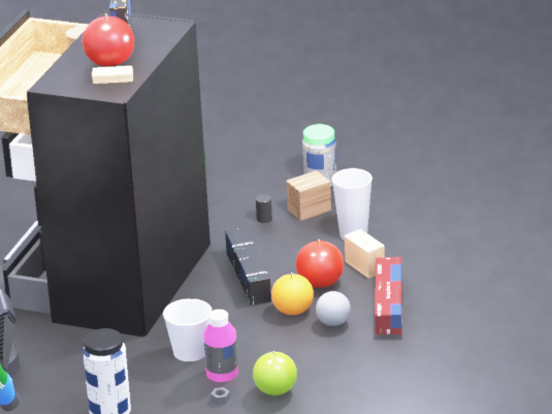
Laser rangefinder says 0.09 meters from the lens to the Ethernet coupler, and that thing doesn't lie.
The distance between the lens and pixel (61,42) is 3.77 meters.
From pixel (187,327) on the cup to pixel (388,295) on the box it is 0.35 meters.
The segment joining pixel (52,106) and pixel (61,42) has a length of 0.31 meters.
